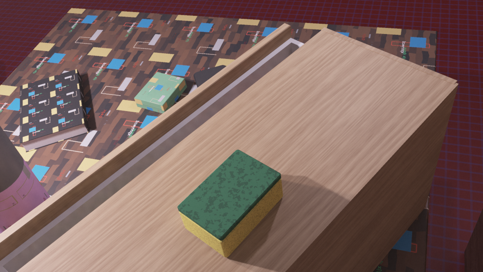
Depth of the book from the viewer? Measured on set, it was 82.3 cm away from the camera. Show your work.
Distance from the camera = 82.3 cm (as stated)
So the depth is 82.3 cm.
